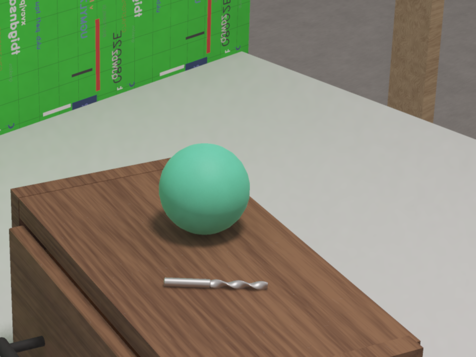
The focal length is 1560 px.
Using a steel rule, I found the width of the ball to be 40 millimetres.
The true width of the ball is 40 millimetres.
